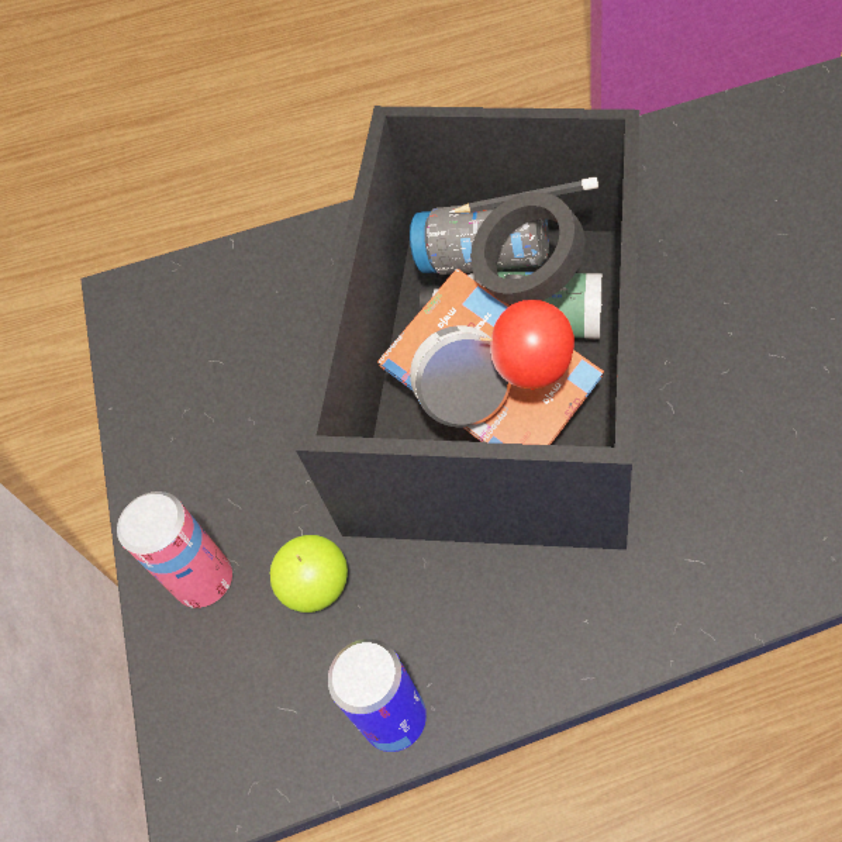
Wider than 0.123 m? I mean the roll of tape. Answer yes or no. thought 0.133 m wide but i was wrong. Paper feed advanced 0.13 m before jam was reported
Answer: no
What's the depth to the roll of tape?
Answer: 0.937 m
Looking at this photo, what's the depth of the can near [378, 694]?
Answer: 0.706 m
